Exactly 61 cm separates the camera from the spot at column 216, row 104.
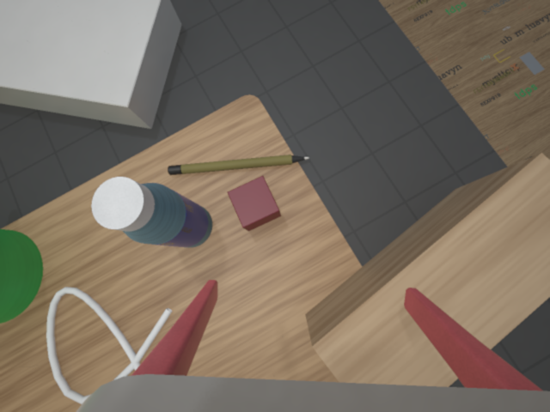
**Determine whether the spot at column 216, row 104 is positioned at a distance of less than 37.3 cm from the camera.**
no

